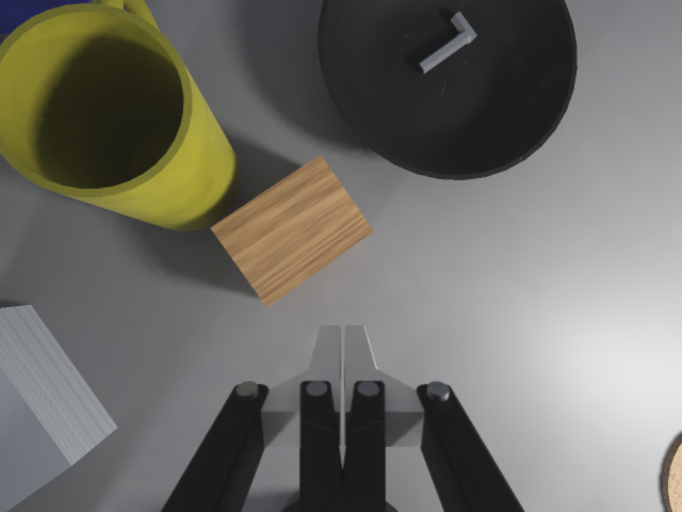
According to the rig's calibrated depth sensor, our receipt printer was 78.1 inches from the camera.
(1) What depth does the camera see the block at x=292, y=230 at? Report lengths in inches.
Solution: 7.9 inches
